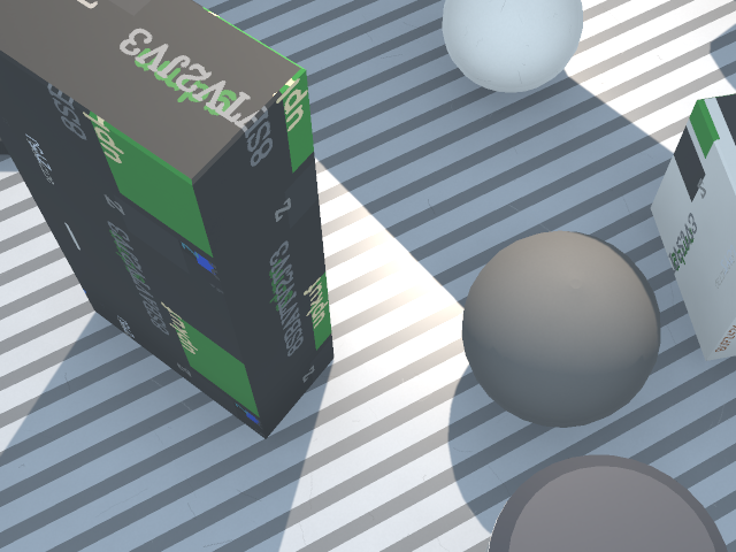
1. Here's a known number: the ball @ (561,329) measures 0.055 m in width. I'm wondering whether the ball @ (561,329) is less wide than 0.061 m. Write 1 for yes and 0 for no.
1
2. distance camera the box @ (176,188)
0.207 m.
